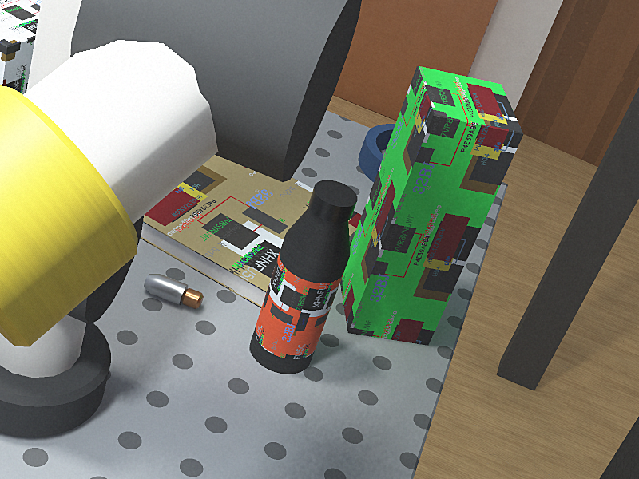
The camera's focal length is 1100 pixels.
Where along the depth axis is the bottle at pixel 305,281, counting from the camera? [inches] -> 29 inches
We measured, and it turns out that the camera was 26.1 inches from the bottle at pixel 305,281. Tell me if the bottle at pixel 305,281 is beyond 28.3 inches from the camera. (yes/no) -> no
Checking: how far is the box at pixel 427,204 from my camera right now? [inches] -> 27.5 inches
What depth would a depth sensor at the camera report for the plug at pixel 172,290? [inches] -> 28.5 inches
